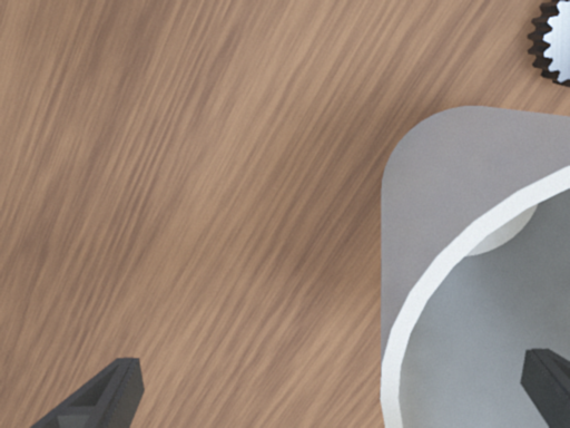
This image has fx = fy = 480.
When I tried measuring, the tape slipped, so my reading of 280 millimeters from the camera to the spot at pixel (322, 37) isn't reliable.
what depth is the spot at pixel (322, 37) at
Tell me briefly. Estimated at 157 millimeters.
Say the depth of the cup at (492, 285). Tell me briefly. 162 millimeters or so.
